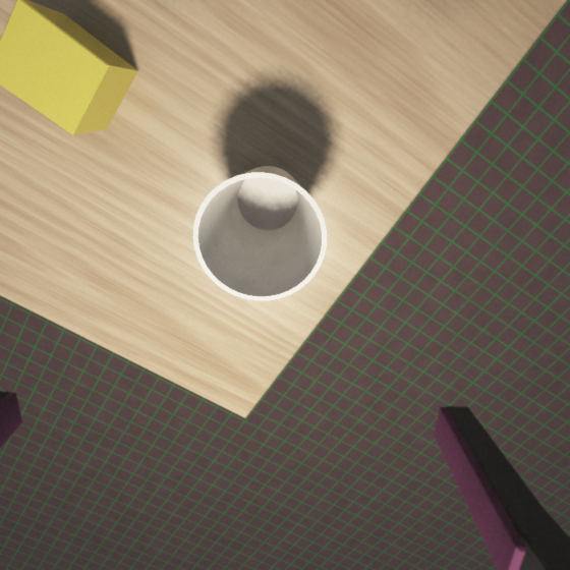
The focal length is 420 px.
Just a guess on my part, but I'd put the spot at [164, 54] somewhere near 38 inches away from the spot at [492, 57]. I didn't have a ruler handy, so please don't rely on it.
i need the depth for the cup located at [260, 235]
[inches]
around 13.9 inches
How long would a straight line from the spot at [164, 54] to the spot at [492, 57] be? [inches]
around 9.6 inches
